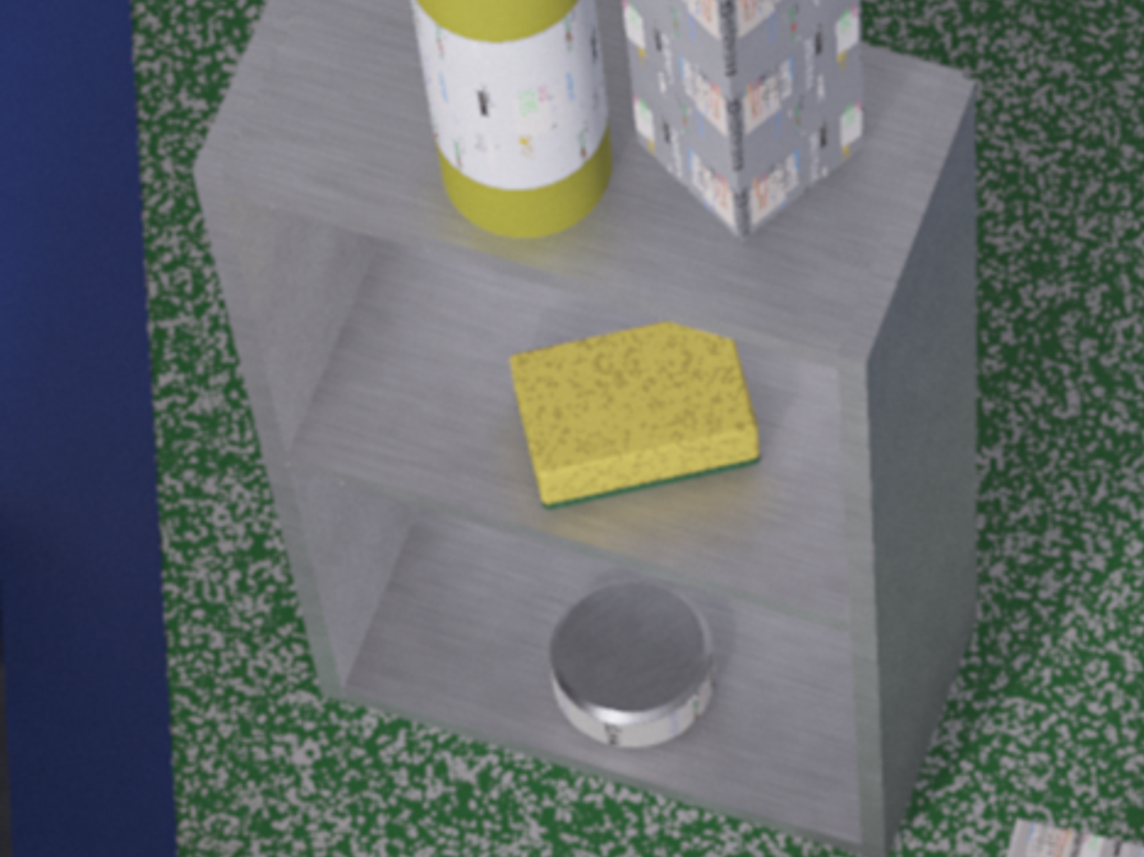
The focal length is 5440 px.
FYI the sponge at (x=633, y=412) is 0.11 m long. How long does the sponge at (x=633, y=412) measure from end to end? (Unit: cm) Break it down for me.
Actual size = 11.0 cm (given)
Answer: 11.0 cm
